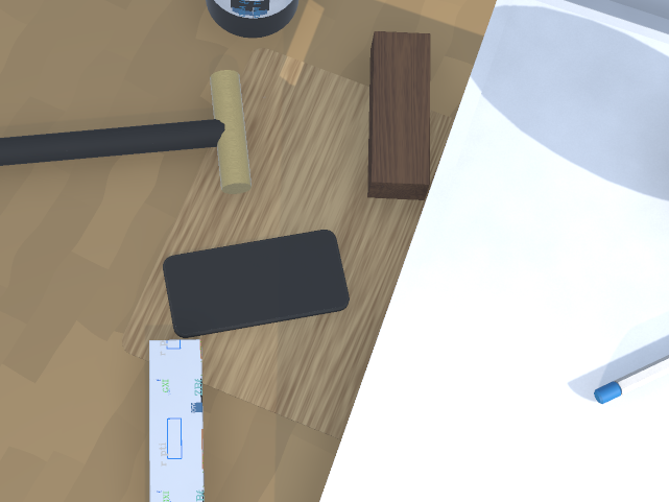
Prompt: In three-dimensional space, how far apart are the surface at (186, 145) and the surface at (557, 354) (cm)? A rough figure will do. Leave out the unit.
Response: 70

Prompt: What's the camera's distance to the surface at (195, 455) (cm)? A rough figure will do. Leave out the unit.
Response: 128

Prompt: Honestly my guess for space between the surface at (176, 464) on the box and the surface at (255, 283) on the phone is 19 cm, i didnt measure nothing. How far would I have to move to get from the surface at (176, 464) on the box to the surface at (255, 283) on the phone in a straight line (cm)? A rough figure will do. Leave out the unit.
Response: 18

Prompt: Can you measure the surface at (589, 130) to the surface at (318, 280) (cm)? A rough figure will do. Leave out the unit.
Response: 61

